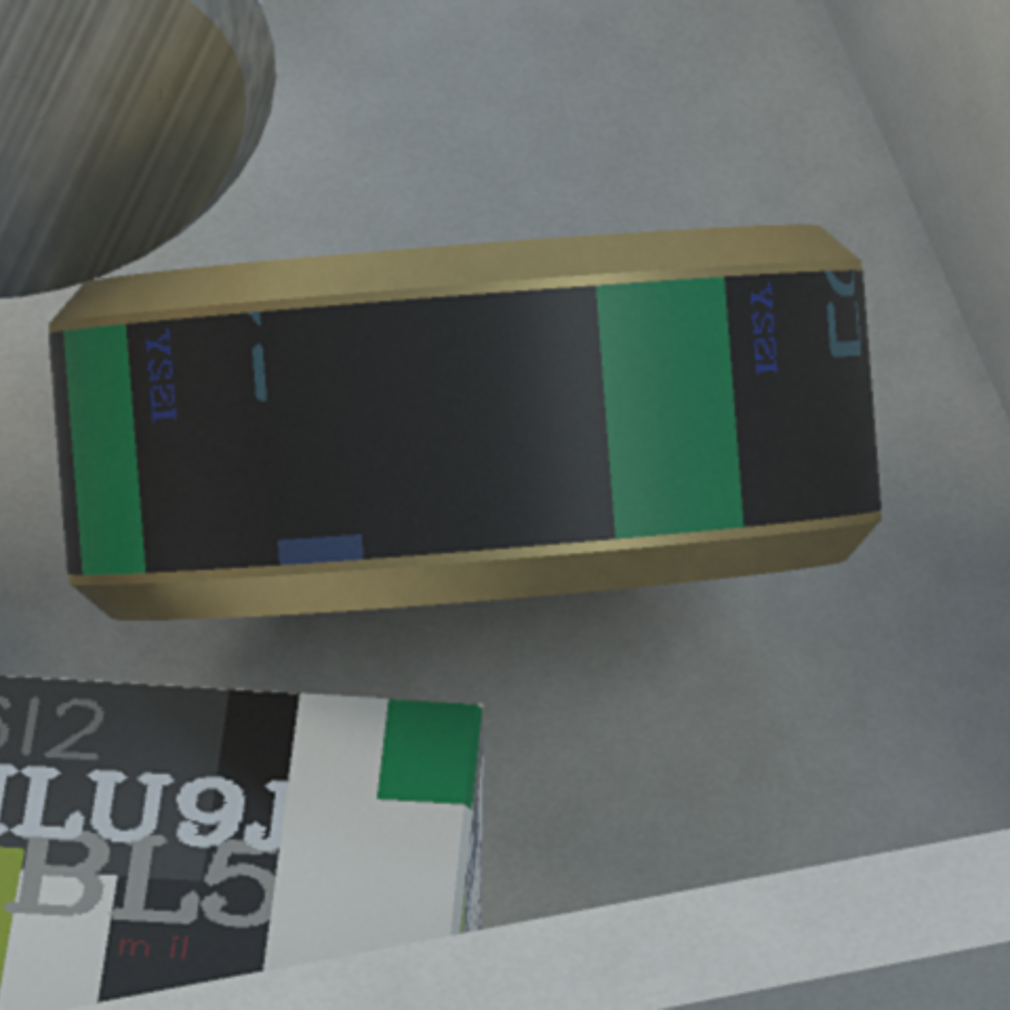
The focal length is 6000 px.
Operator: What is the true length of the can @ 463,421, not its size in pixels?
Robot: It's 3.3 inches long.
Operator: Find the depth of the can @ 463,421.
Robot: 23 inches or so.
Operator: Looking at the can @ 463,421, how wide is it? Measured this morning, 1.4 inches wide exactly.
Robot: 1.4 inches wide.
